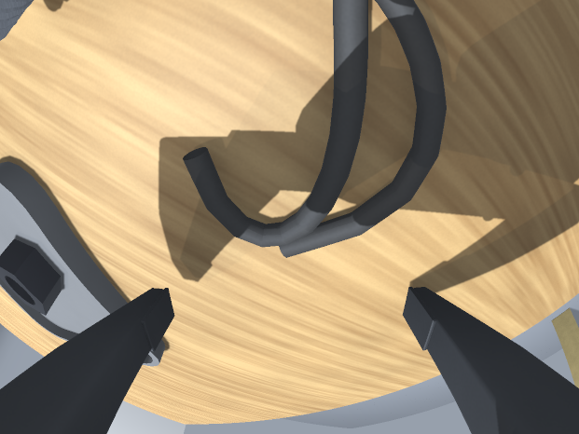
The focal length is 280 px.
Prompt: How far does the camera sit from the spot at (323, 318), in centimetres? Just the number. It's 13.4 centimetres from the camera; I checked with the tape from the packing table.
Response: 13.4

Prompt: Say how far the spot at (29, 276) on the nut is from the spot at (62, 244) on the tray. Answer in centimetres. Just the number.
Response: 5.6

